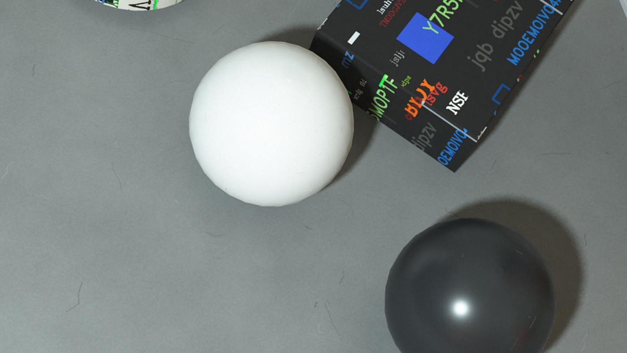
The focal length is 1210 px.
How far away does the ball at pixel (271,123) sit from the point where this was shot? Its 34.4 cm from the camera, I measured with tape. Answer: 34.4 cm
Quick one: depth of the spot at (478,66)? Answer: roughly 39.6 cm
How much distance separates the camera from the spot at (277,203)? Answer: roughly 36.2 cm
